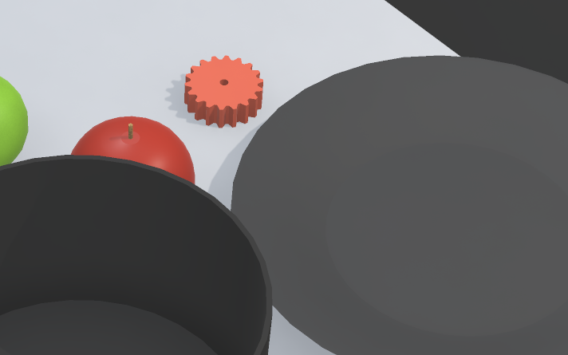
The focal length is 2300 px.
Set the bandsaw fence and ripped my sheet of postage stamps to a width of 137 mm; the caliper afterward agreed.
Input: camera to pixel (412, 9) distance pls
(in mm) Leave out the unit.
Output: 1820
